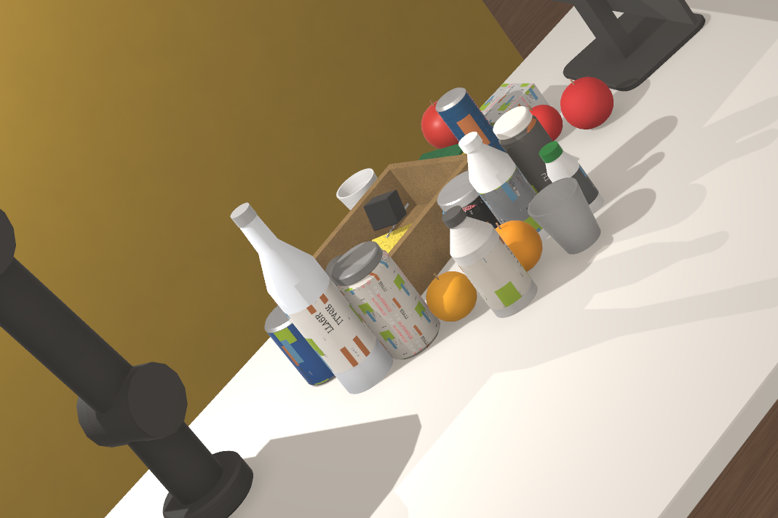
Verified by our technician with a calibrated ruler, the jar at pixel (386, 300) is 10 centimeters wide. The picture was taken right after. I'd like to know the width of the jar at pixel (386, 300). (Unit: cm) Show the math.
Physical span ≈ 10.0 cm (given)
So the width is 10.0 cm.
